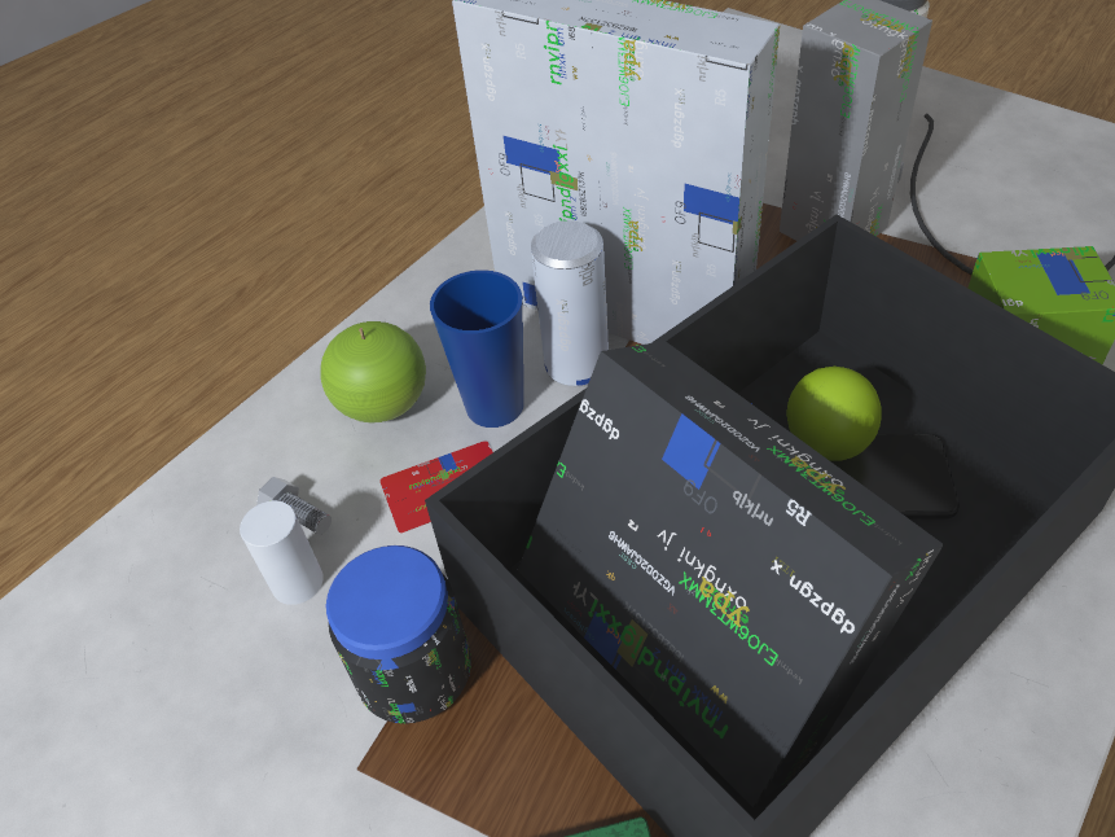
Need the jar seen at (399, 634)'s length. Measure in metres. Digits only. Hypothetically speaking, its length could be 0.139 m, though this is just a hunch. 0.112
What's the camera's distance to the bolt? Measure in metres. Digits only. 0.711
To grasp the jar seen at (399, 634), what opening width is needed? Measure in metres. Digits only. 0.07
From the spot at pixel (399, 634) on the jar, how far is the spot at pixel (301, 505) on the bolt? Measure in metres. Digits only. 0.197
